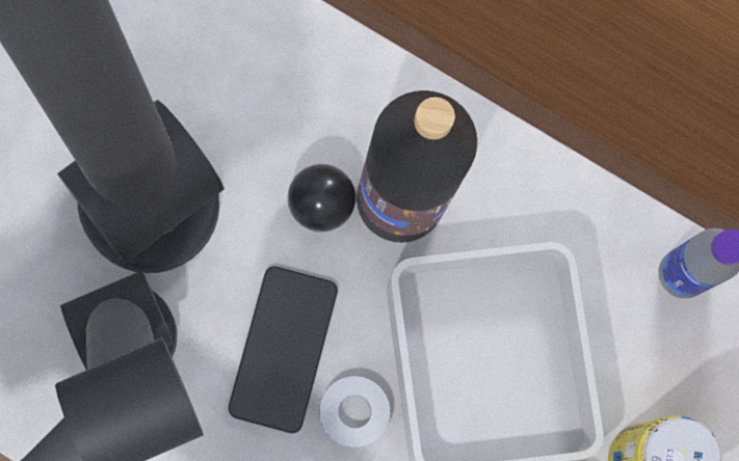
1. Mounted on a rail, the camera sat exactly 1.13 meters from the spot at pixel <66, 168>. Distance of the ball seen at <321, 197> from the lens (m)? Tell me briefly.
It's 1.2 meters away.
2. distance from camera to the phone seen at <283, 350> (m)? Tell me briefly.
1.22 meters.
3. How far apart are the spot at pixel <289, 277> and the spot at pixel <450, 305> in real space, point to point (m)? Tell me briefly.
0.14 meters
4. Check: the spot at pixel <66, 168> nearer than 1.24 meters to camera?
yes
